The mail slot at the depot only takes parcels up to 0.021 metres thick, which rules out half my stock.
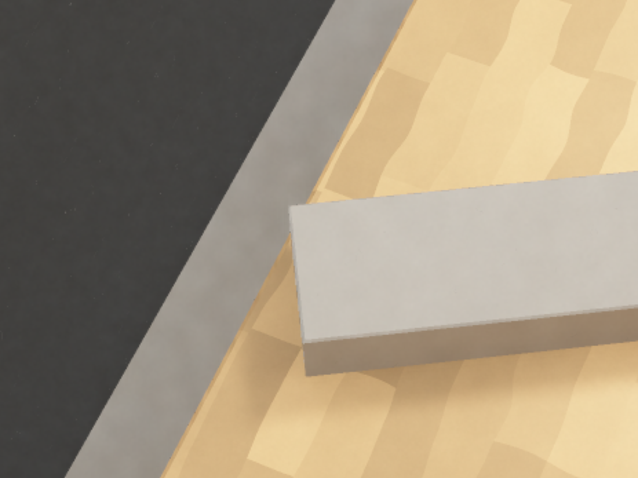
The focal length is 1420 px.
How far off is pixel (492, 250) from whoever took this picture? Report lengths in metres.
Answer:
0.529 metres.
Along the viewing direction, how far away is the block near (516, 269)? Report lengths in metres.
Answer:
0.525 metres.
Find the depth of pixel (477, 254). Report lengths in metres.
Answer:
0.529 metres.
